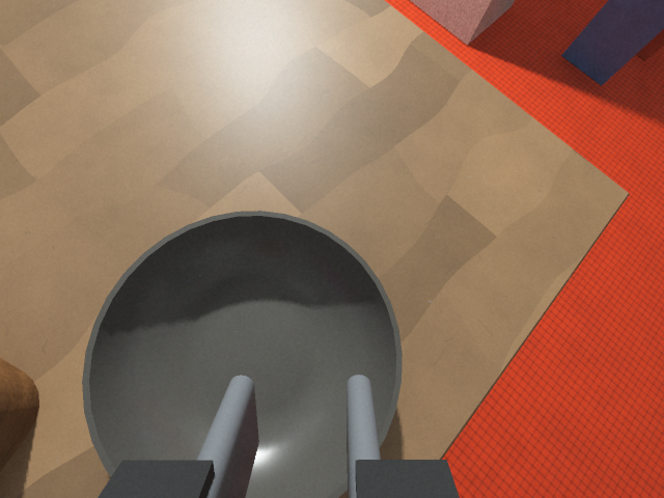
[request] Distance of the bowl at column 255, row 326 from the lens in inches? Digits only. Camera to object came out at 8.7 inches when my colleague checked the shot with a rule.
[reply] 8.7
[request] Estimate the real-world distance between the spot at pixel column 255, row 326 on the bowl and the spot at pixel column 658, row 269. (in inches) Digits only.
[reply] 52.3
